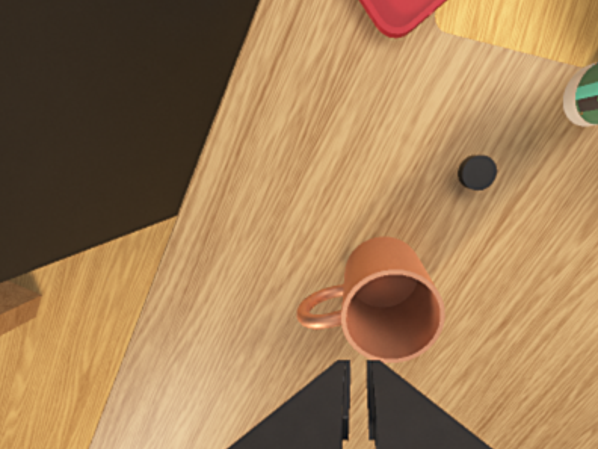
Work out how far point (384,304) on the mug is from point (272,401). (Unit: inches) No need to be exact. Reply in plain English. That's roughly 6 in.
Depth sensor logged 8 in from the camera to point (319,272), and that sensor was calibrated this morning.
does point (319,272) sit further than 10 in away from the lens Nope.
